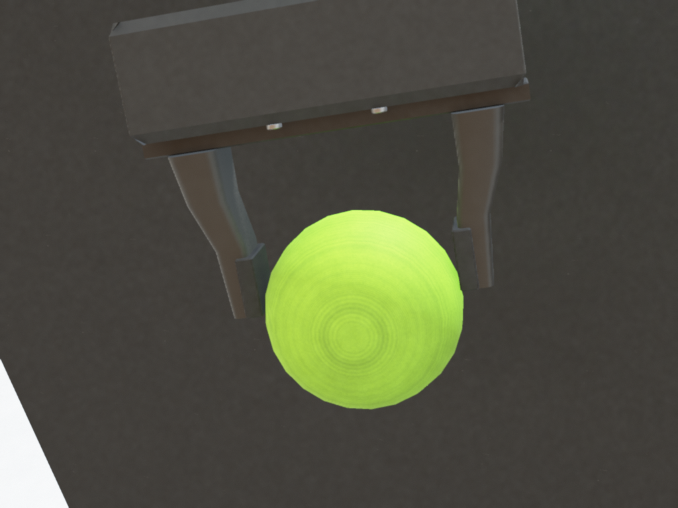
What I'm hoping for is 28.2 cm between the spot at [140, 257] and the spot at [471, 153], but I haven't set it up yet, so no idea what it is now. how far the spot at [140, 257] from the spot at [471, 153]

31.4 cm

